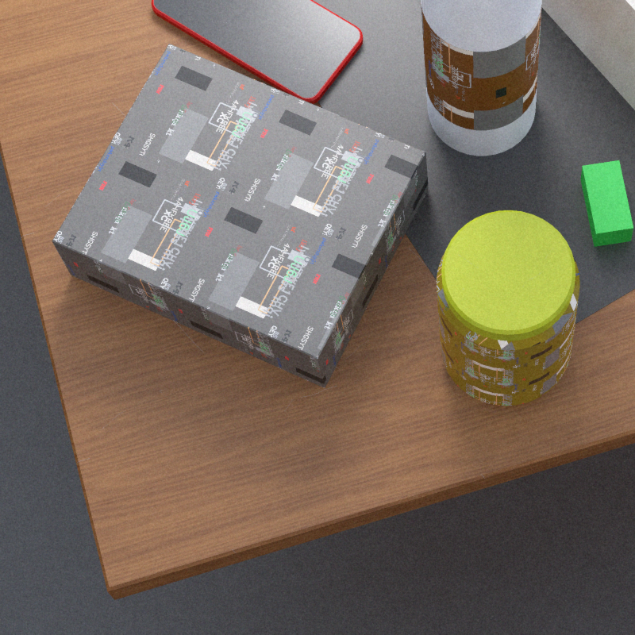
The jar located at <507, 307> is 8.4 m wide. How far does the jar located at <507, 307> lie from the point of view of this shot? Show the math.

8.4 m can't be right, so I'll go by the picture.
True size ≈ 8.4 cm
Edges: (438, 307), (576, 307)
Size in the image = 576 − 438 = 138 px
Focal length ≈ 1860 px
Depth = focal length × true size / size in the image = 1860 × 8.4 / 138 = 113.2 cm
